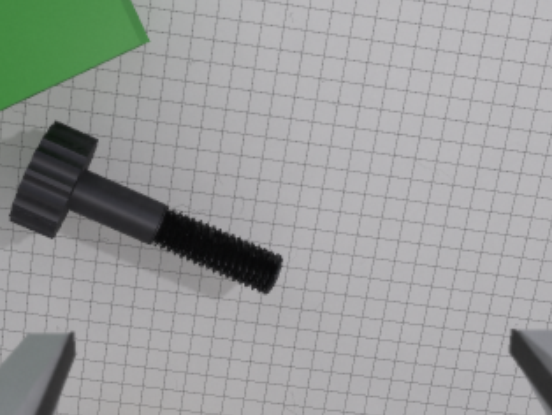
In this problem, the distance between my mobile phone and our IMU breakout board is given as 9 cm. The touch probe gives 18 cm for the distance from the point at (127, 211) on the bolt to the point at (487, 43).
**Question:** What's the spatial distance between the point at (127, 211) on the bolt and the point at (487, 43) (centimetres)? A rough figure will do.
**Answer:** 18 cm

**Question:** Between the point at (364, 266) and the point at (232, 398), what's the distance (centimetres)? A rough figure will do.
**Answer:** around 9 cm

